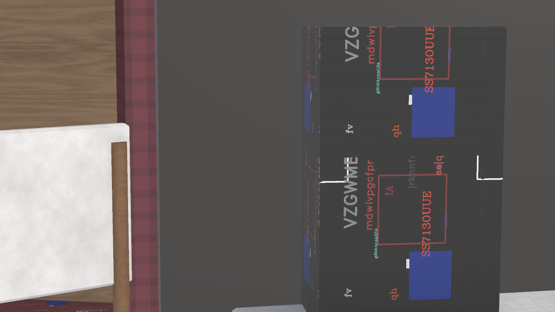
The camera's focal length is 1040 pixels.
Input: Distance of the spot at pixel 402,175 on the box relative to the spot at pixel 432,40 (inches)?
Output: 2.7 in
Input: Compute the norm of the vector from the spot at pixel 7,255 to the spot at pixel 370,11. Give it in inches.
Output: 36.5 in
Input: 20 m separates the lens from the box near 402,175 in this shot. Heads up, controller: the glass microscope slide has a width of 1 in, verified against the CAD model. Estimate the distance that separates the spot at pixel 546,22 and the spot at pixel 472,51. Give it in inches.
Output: 18.4 in
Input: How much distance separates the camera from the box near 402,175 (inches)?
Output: About 20.2 in, going by the photo. Is 20 m a typo?
